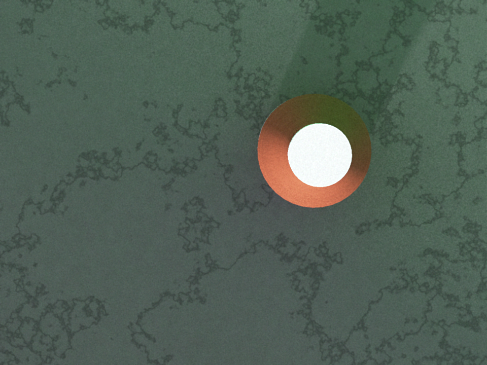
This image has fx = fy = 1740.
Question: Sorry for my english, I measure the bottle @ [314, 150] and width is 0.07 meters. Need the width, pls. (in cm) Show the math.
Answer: Actual size ≈ 7.0 cm (given)
So the width is 7.0 cm.
